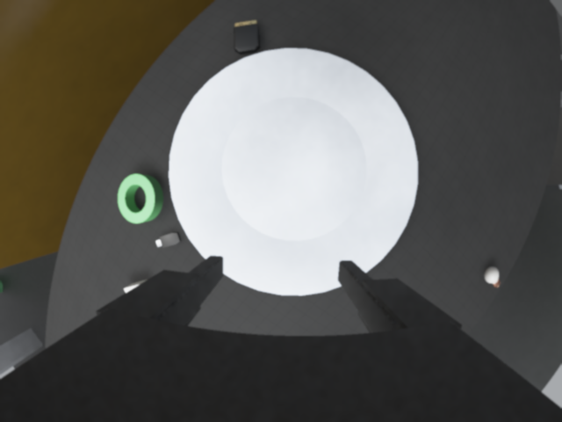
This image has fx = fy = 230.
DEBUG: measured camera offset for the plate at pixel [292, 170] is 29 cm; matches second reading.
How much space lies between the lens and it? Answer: 29 cm
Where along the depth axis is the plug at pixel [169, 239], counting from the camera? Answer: Around 30.1 cm
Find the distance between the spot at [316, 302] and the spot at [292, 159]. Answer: Around 19.7 cm
